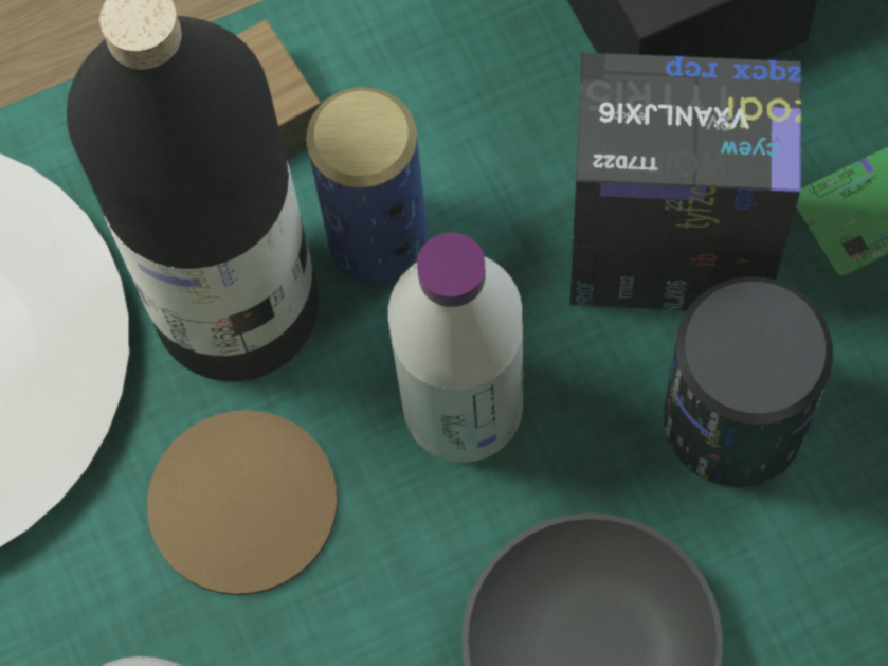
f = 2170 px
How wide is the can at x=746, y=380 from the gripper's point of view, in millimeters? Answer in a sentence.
The width of the can at x=746, y=380 is 70mm.
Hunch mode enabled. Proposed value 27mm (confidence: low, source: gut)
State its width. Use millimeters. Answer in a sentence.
The can at x=746, y=380 has a width of 70mm.
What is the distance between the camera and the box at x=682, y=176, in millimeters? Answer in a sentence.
The camera depth at the box at x=682, y=176 is 999mm.
